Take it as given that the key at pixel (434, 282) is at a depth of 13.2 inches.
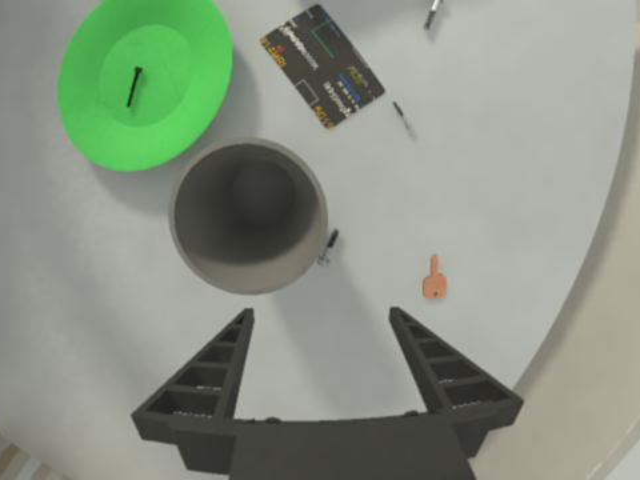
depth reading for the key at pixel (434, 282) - 13.2 inches
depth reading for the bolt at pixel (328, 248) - 12.2 inches
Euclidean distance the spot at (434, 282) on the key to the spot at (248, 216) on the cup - 8.1 inches
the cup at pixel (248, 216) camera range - 11.8 inches
